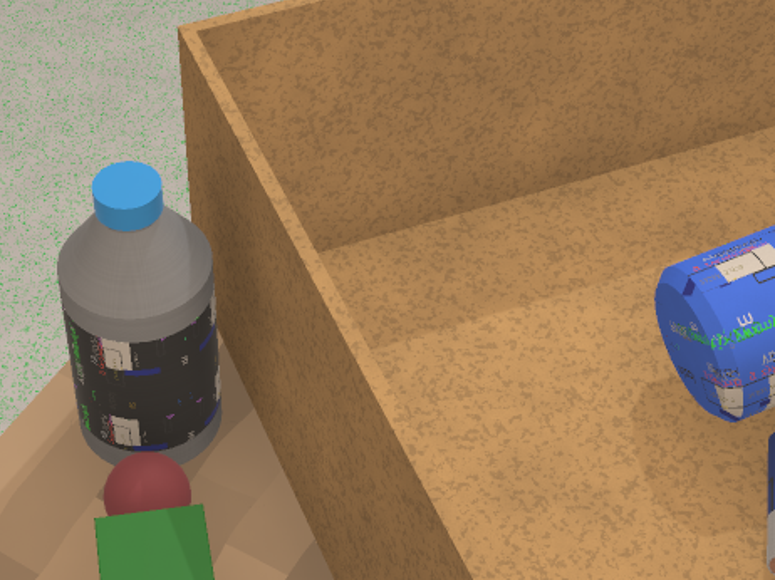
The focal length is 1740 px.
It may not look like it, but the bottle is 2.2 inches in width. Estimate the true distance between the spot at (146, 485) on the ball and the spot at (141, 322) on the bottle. Straight line: 2.4 inches.
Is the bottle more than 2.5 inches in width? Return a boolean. False
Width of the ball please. 1.2 inches wide.
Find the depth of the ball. 24.8 inches.
